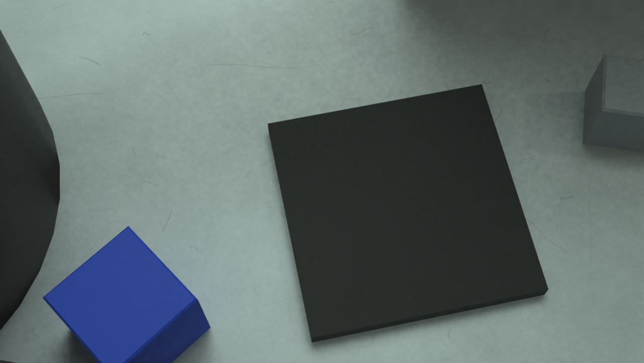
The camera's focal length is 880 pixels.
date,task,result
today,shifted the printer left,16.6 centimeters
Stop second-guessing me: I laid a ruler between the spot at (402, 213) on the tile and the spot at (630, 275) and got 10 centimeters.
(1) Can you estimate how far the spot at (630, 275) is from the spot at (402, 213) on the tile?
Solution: I get 10 centimeters.
